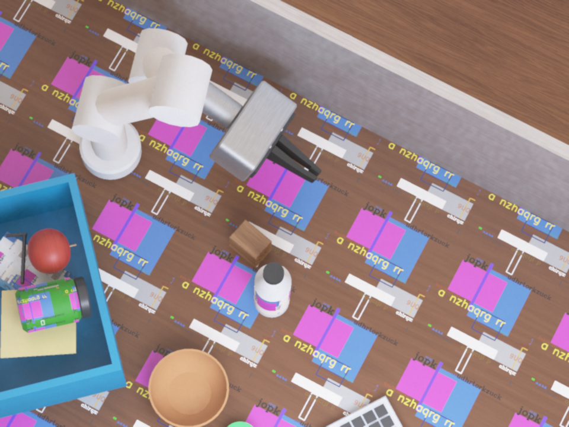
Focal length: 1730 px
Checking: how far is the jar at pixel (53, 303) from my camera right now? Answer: ~2.43 metres
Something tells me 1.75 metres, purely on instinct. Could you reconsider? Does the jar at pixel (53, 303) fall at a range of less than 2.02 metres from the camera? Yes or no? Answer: No
